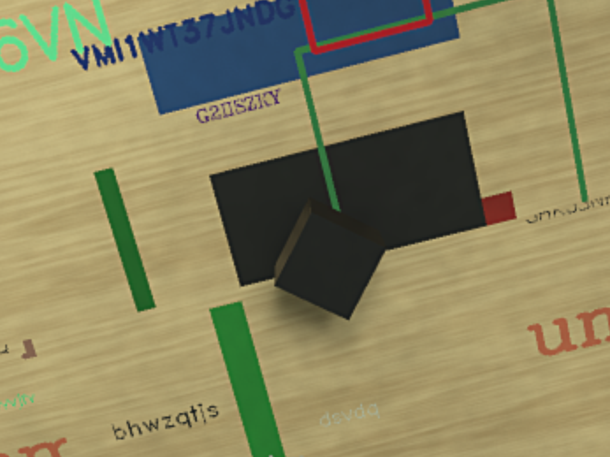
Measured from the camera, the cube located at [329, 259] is 0.356 m away.
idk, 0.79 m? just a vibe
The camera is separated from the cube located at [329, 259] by 0.356 m.
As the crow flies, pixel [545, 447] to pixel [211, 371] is 0.157 m.
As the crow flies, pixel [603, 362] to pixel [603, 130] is 0.104 m.
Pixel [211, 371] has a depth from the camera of 0.401 m.
